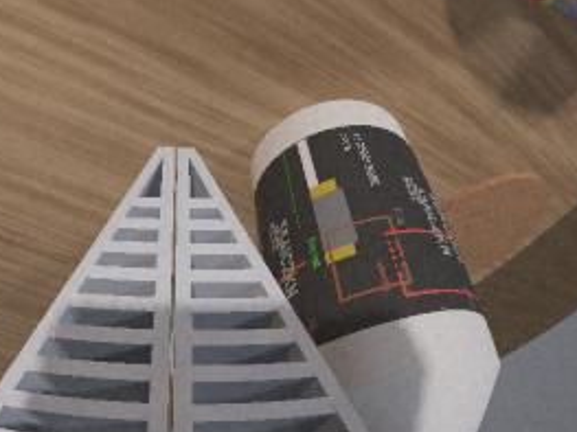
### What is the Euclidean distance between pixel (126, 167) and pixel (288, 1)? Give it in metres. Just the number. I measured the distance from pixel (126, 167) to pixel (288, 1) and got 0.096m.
0.096

